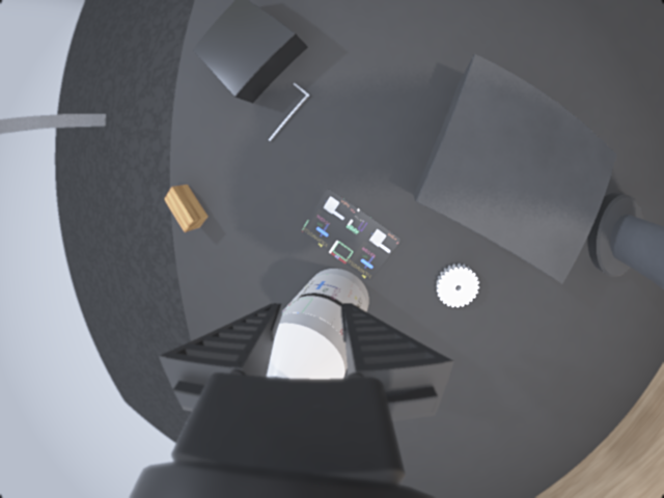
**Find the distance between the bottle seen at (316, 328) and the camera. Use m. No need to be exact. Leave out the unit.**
0.17

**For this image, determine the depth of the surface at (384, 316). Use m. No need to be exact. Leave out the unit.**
0.26

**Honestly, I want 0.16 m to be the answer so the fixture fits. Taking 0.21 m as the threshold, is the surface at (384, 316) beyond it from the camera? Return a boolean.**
True

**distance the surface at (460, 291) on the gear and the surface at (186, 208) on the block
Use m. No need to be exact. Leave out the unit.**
0.31

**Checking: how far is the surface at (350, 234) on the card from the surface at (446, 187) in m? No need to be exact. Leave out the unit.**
0.11

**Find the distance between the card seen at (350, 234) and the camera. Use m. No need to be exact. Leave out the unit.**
0.25

